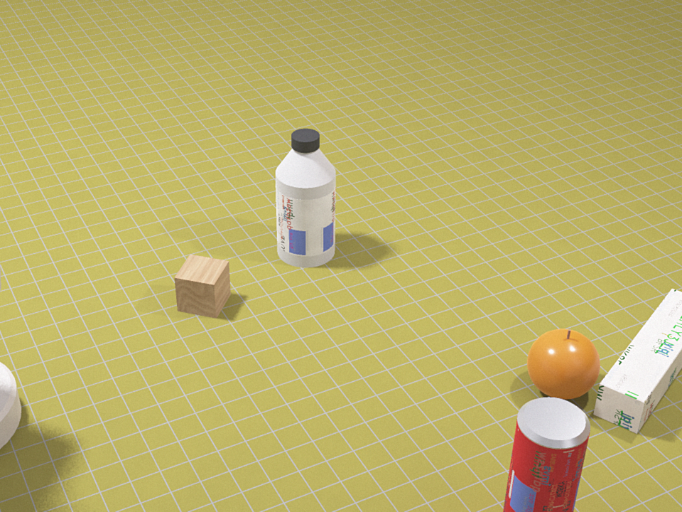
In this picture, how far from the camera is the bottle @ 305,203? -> The depth is 1108 millimetres.
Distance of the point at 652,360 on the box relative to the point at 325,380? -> Somewhere around 304 millimetres.
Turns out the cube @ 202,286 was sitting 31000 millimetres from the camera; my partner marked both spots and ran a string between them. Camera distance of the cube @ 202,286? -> Roughly 1060 millimetres. The 31000 millimetres figure must have the wrong number or unit.
